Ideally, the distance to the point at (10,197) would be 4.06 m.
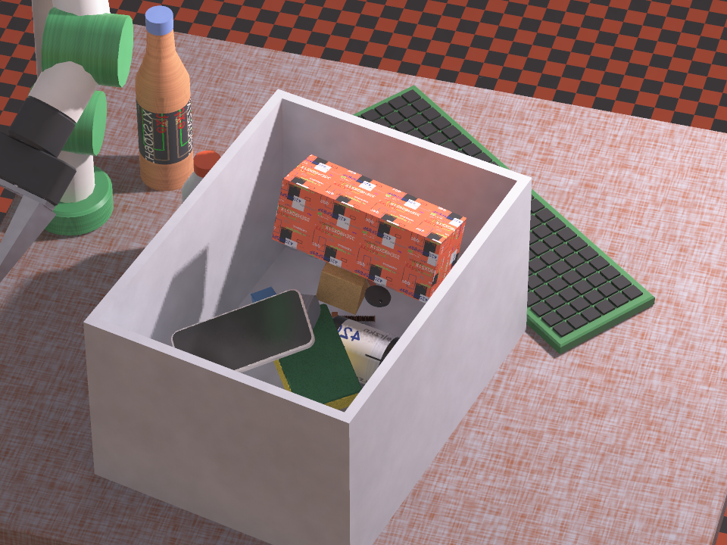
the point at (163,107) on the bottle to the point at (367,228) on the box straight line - 0.39 m
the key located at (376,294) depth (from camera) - 3.95 m
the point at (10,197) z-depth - 5.48 m
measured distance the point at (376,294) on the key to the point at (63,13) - 0.46 m
